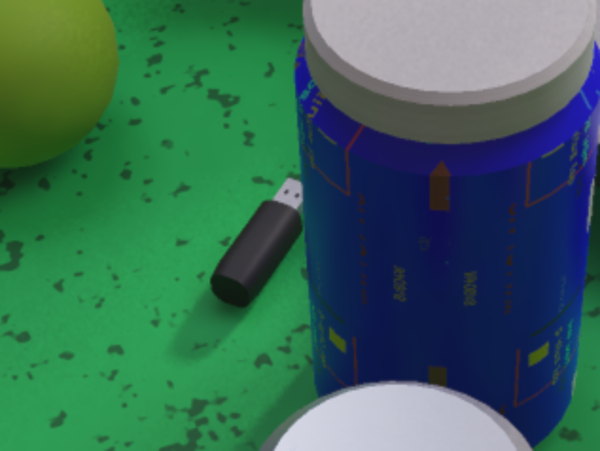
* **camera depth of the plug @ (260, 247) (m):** 0.523
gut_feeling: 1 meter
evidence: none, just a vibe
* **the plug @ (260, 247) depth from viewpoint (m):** 0.523
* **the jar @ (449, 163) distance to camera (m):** 0.397
